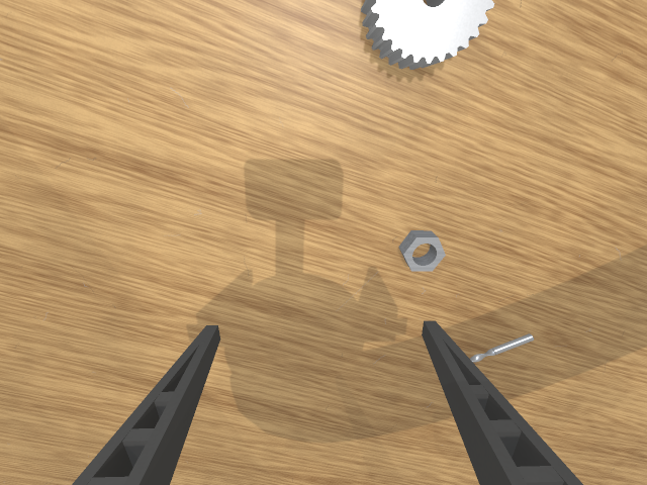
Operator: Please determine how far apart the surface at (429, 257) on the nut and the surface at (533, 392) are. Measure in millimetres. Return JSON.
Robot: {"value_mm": 139}
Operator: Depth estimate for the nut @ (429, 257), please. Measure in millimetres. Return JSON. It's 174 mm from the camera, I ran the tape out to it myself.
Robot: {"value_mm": 174}
